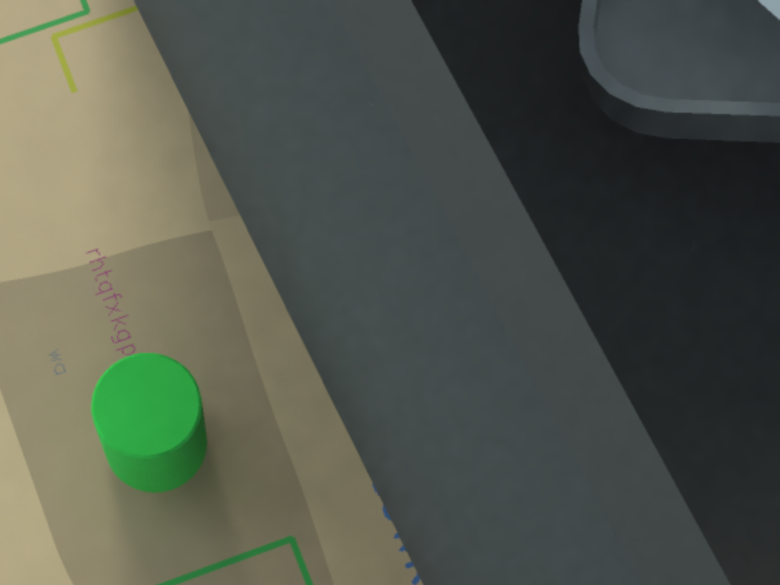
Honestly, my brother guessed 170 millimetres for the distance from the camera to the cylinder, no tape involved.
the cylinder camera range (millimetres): 390
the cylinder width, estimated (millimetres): 23
